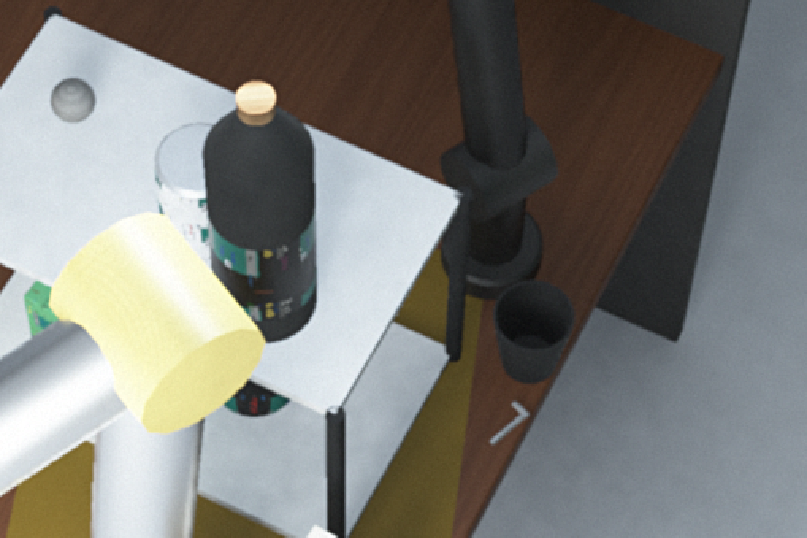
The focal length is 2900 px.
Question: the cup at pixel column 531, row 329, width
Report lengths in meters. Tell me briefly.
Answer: The cup at pixel column 531, row 329: about 0.07 metres.

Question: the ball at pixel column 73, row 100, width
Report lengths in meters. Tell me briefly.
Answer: roughly 0.04 metres

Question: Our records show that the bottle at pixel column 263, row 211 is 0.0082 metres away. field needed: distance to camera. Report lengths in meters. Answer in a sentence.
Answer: It looks closer to 2.26 metres, so I'd double-check that 0.0082 metres.

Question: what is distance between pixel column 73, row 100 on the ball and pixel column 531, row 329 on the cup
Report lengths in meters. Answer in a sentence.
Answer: It's about 0.53 metres.

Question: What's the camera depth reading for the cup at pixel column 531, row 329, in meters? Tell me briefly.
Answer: 2.77 metres, roughly.

